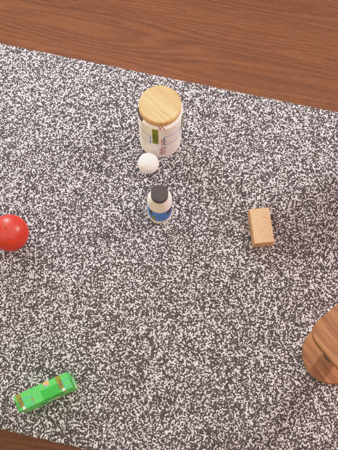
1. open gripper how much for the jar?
The jar: about 3 inches.
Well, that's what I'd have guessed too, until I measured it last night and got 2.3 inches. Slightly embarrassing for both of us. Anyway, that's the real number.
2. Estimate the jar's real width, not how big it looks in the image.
2.3 inches
